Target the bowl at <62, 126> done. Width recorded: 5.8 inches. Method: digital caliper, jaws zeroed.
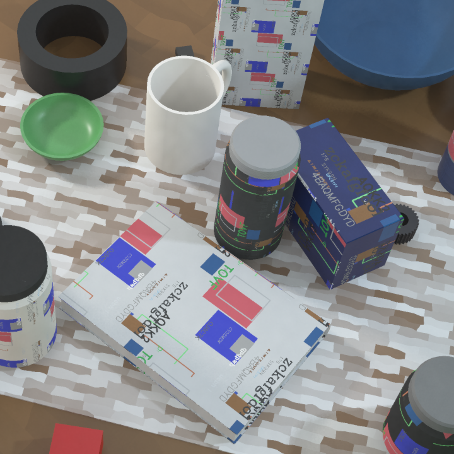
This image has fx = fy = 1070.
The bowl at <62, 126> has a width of 5.8 inches.
